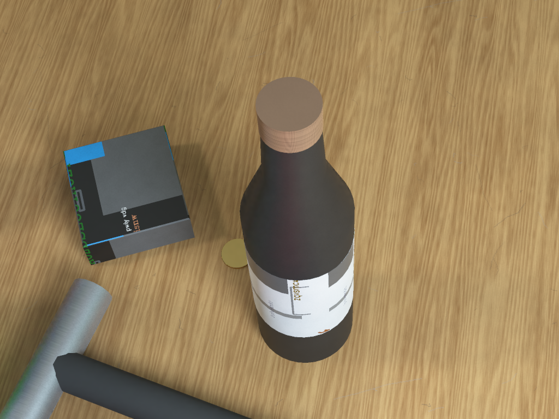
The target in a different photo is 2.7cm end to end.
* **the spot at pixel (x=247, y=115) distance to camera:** 74.7cm
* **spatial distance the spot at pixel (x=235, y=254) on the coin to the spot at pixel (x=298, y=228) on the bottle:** 17.7cm
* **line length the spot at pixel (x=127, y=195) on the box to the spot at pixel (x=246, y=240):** 16.4cm
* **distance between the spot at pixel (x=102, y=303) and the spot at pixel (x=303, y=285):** 16.1cm
